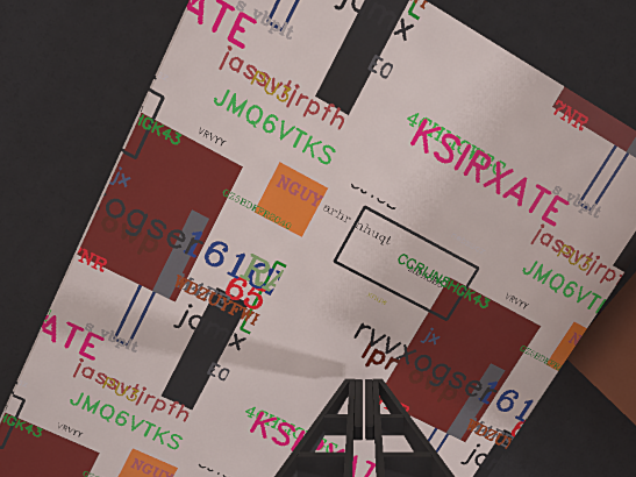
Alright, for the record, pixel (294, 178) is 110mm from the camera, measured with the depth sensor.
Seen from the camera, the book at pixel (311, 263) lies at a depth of 114mm.
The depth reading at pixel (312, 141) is 108mm.
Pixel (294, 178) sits 110mm from the camera.
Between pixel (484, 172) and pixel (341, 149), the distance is 33mm.
